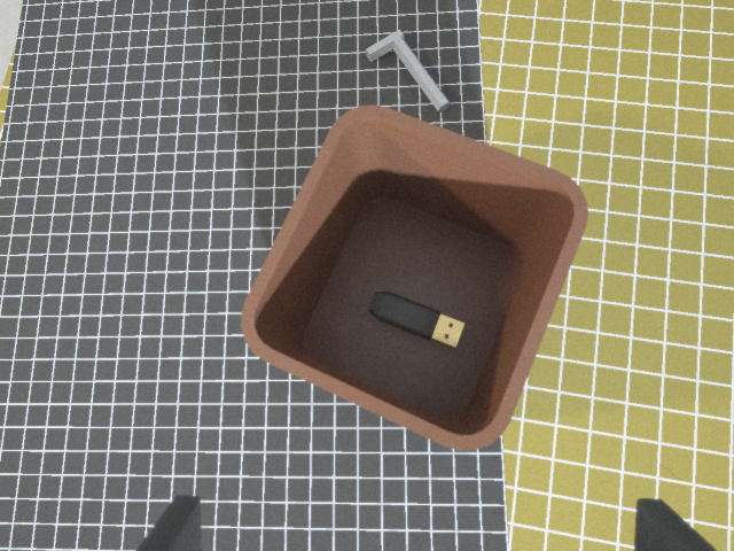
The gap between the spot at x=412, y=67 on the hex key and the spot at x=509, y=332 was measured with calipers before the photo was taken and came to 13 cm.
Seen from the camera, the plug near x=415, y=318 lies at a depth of 21 cm.
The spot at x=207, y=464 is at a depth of 21 cm.
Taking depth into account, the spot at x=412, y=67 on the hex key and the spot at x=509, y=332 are 13 cm apart.
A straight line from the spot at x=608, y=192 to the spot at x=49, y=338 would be 25 cm long.
